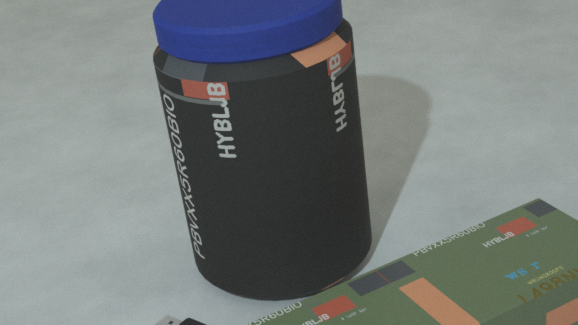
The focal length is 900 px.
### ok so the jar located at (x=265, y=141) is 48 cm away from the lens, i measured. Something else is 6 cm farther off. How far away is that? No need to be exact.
54 cm.

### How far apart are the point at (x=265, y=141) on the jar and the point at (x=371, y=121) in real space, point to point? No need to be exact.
Around 27 cm.

